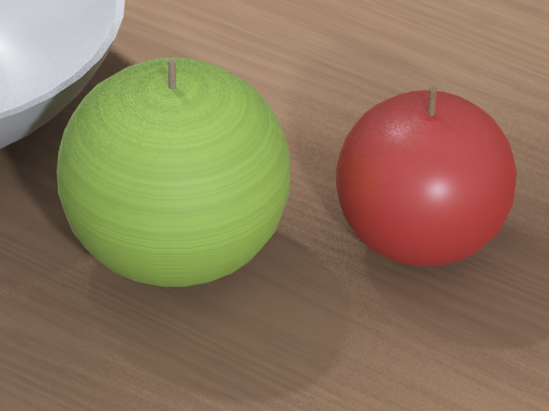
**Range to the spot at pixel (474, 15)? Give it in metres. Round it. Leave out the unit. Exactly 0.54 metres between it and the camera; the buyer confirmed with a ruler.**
0.54

